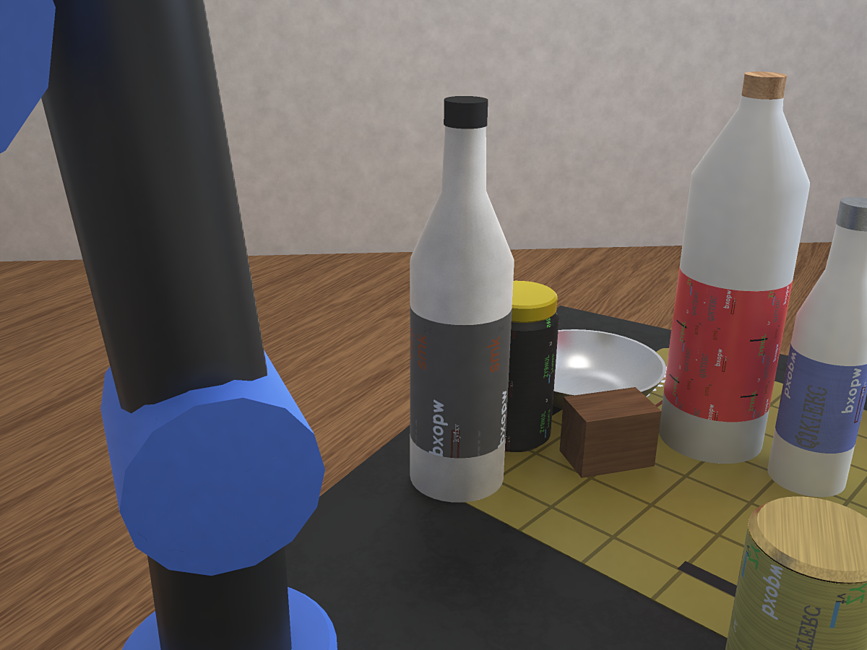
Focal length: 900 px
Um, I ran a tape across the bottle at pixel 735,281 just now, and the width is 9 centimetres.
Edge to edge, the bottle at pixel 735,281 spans 9 centimetres.
